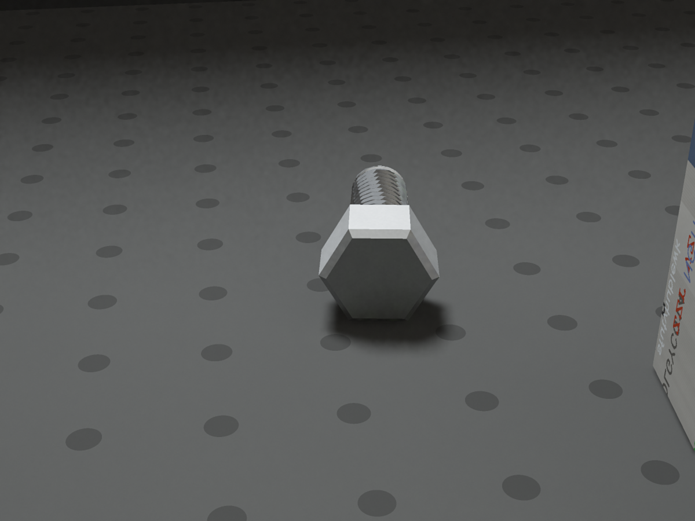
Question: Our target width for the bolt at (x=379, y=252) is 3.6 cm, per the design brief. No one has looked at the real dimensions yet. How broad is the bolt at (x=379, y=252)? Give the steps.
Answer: Depth ≈ 23.5 cm
Edge pixels: (319, 276), (422, 228)
Size in the image = √((422 − 319)² + (276 − 228)²) = 114 px
Focal length ≈ 980 px
Physical size = depth × size in the image / focal length = 23.5 × 114 / 980 = 2.7 cm
